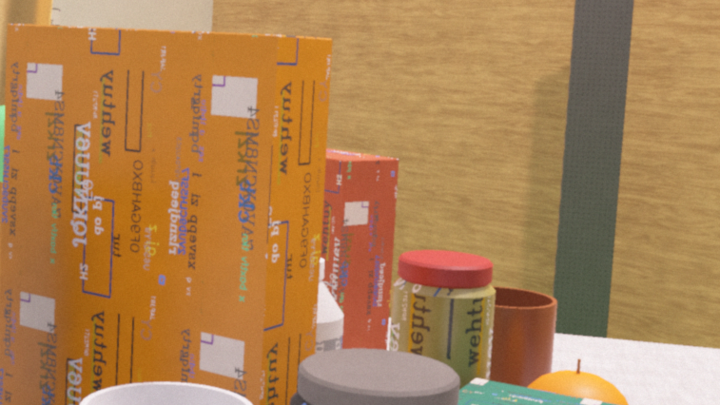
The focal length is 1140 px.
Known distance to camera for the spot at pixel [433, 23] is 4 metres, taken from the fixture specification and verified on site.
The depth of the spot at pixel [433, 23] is 4 metres.
